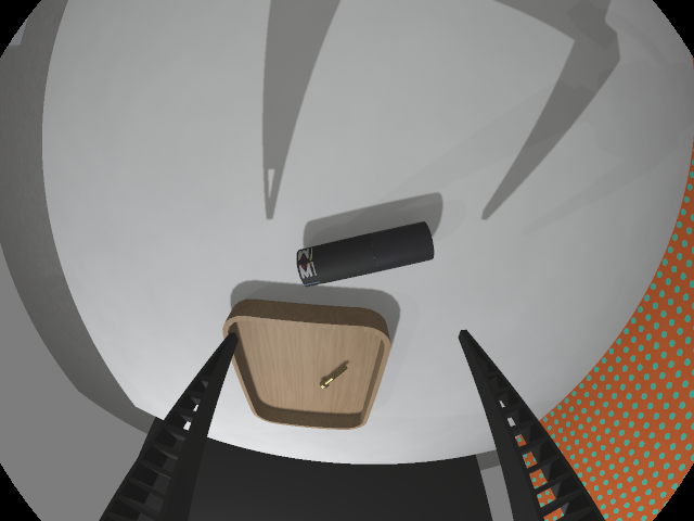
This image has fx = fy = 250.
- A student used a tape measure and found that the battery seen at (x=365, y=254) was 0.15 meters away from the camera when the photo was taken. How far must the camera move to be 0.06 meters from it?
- 0.09 meters
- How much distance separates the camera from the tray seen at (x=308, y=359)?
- 0.23 meters
